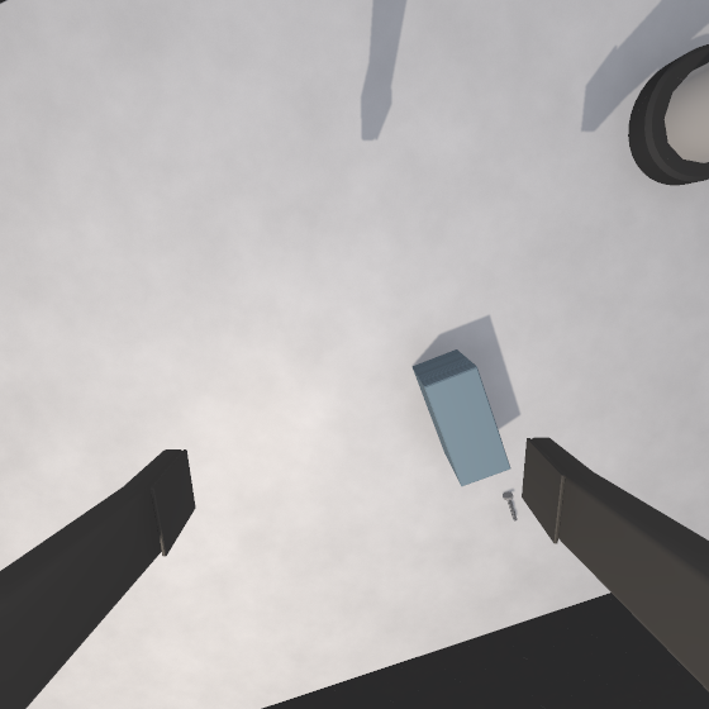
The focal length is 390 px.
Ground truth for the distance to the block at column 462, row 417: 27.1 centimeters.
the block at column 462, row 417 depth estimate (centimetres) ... 27.1
